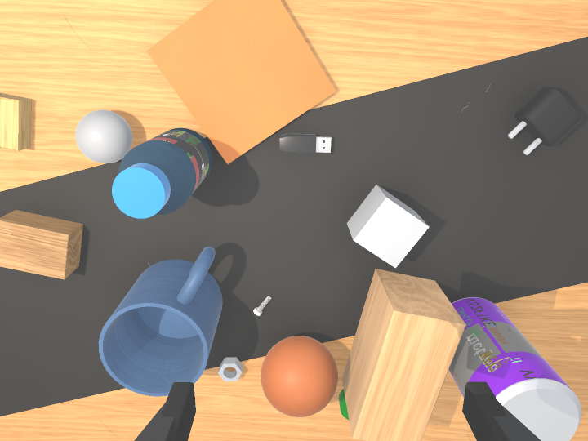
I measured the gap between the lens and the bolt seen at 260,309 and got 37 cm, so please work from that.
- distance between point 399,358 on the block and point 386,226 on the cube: 9 cm.
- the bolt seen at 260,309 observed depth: 37 cm.
